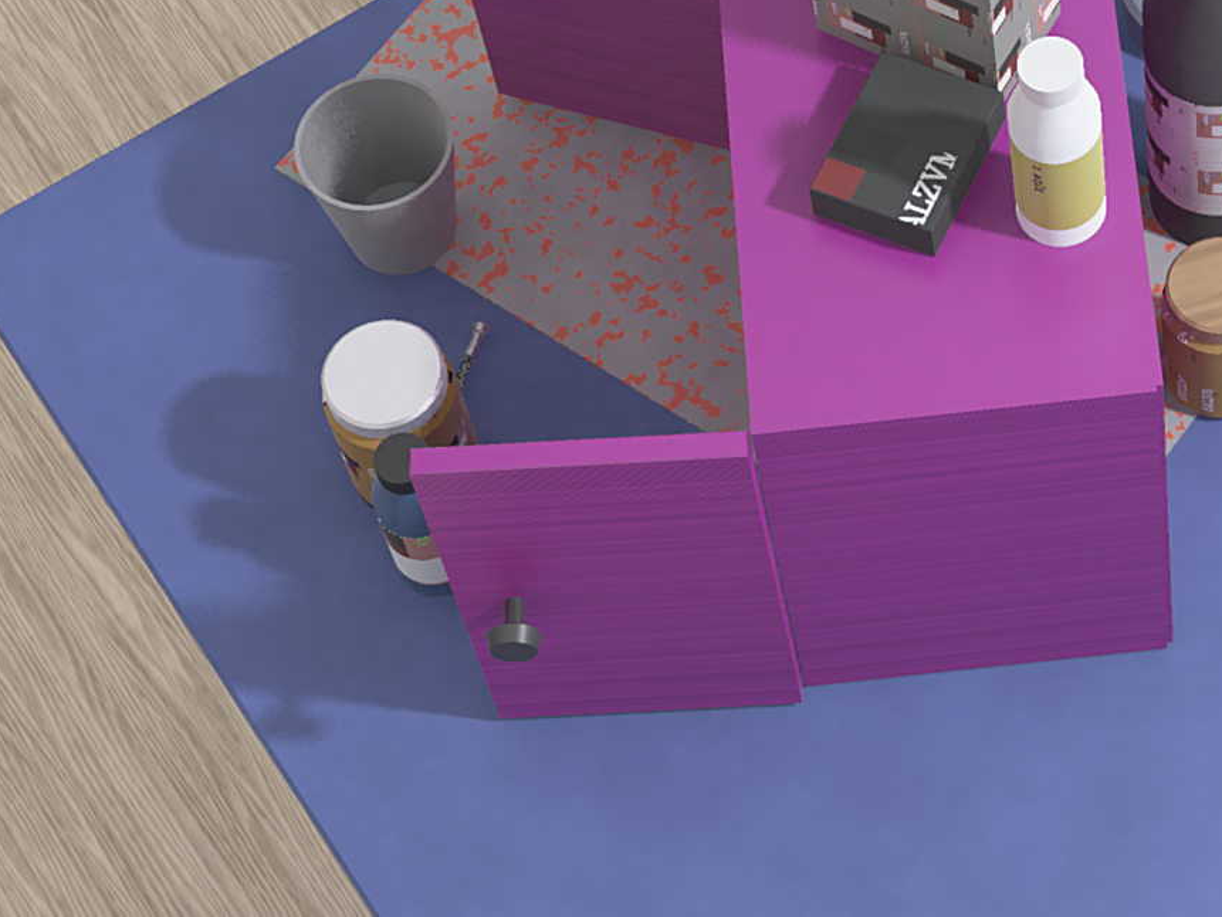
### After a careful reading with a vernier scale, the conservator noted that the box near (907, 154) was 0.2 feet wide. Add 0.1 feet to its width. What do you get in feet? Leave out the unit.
0.3

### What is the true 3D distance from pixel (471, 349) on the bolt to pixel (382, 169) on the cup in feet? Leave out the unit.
0.4

